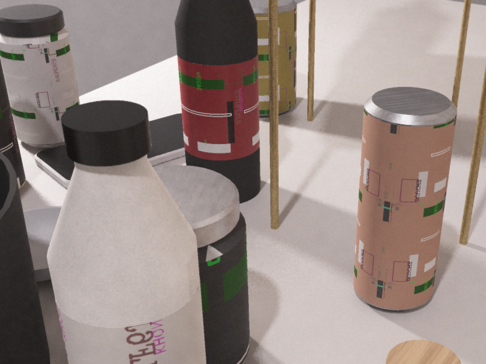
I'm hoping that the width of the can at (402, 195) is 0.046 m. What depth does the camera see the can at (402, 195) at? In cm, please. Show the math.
Real span ~ 5.1 cm
Endpoints: (358, 196), (444, 202)
Span in the image = sqrt((444 - 358)**2 + (202 - 196)**2) = 86 px
Focal length ~ 710 px
Depth = focal length * real span / span in the image = 710 * 5.1 / 86 = 42.1 cm
